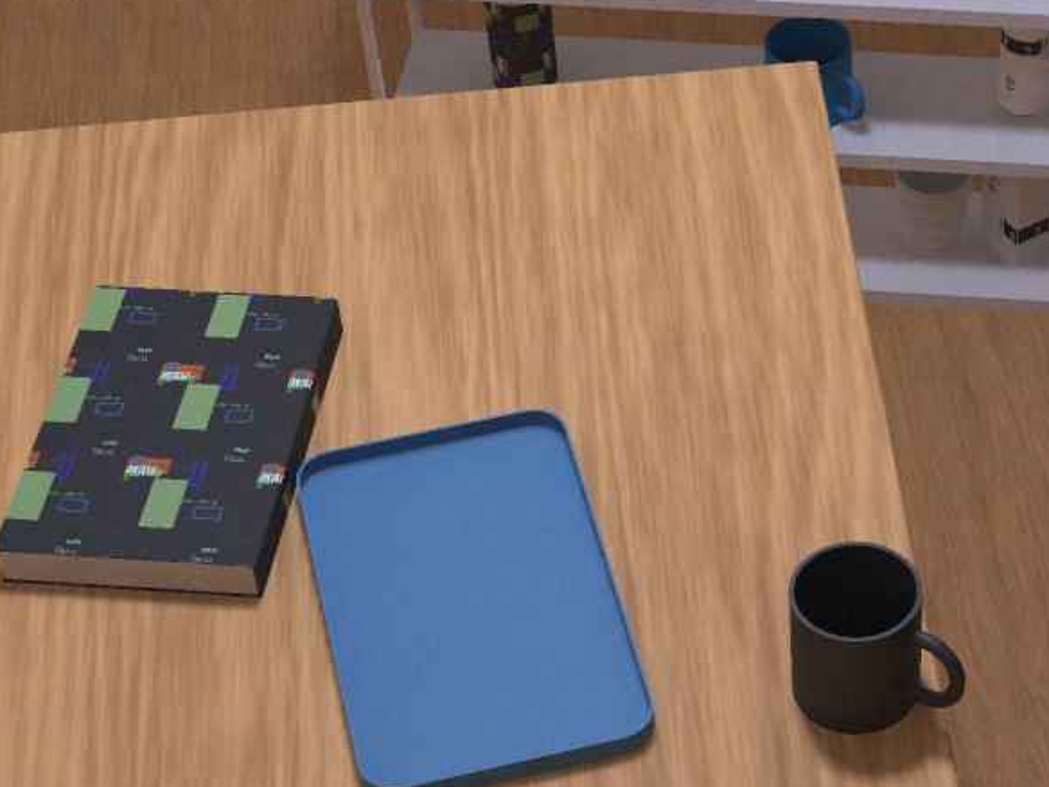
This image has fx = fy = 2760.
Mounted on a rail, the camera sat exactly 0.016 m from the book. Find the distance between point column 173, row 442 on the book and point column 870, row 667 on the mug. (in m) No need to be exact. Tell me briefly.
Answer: Just about 0.5 m.
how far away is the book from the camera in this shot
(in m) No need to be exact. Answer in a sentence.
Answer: About 1.8 m, going by the photo. Is 0.016 m a typo?
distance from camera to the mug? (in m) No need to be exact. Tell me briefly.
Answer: About 1.6 m.
